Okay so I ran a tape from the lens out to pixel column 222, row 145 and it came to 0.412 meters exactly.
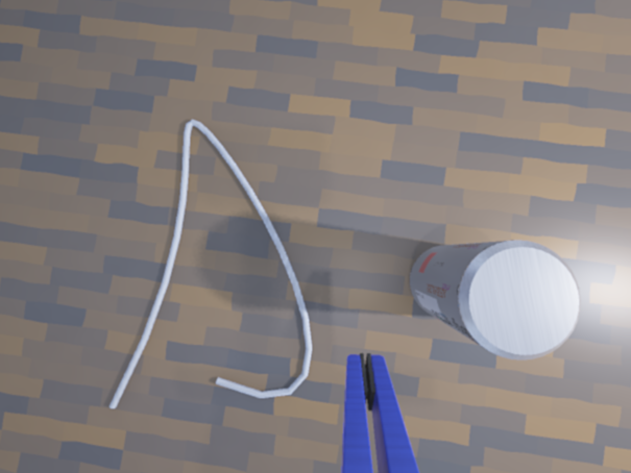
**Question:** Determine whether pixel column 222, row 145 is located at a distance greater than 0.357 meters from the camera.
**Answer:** Yes.

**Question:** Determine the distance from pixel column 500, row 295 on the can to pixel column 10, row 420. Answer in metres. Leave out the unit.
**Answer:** 0.579

